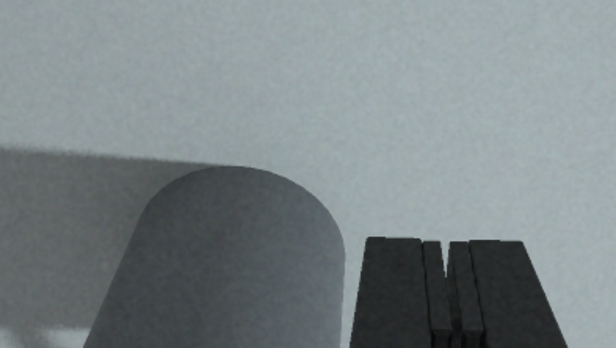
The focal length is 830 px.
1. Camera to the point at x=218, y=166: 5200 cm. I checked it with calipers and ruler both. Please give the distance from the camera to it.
Roughly 30 cm. The 5200 cm figure must have the wrong number or unit.
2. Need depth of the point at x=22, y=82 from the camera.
28.8 cm.
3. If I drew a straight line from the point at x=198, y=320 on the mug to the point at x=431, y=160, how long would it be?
10.6 cm.
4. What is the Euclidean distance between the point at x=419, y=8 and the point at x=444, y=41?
1.4 cm.
